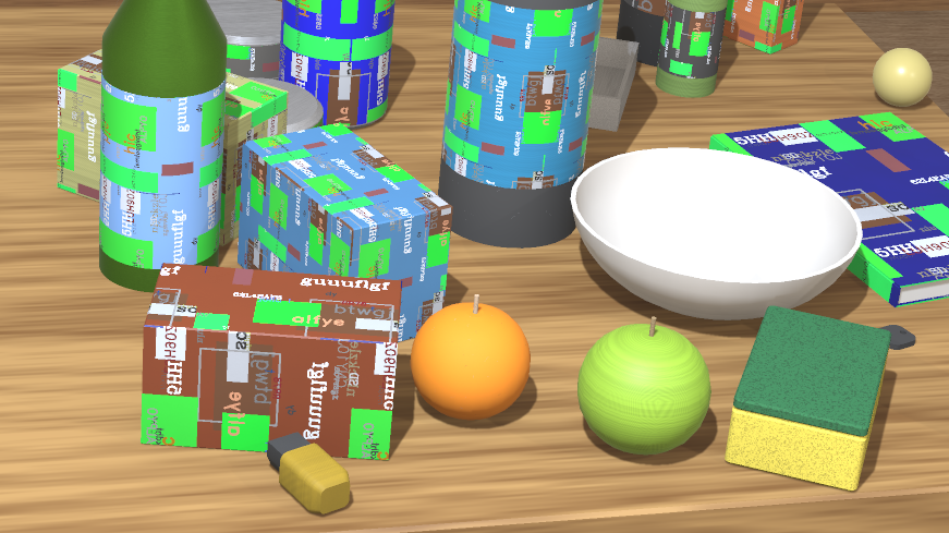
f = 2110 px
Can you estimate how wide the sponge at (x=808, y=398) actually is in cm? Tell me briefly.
Probably around 7 cm.
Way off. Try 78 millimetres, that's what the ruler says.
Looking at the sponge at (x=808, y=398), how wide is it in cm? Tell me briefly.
7.8 cm
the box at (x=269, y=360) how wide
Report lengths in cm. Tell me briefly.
13.7 cm
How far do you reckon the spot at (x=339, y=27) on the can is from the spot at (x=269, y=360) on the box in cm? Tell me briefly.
I get 42.6 cm.
